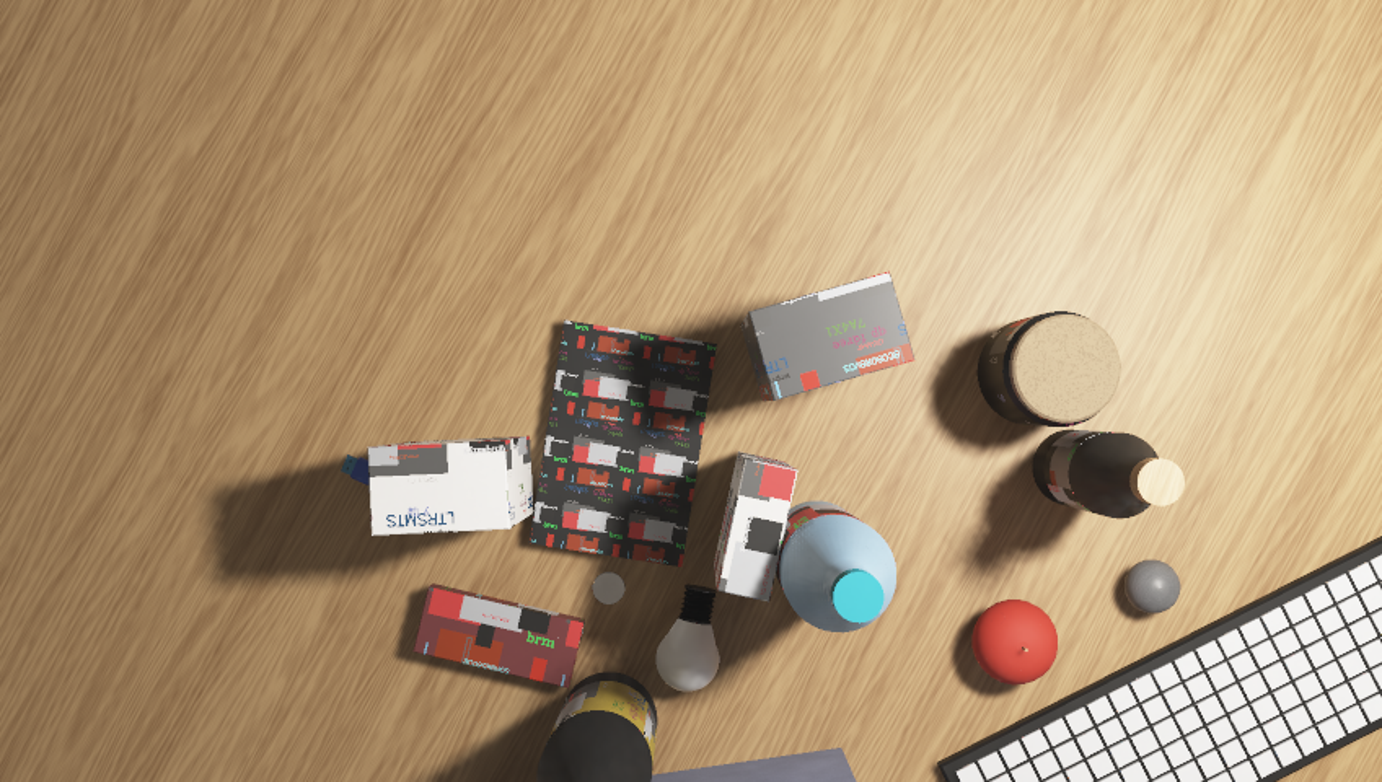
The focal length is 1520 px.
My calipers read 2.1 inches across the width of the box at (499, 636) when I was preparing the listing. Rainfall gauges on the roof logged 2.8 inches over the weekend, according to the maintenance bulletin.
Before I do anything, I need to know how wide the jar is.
3.2 inches

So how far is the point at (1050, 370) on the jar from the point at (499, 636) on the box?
18.4 inches

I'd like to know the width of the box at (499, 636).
2.1 inches

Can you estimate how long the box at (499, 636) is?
4.9 inches

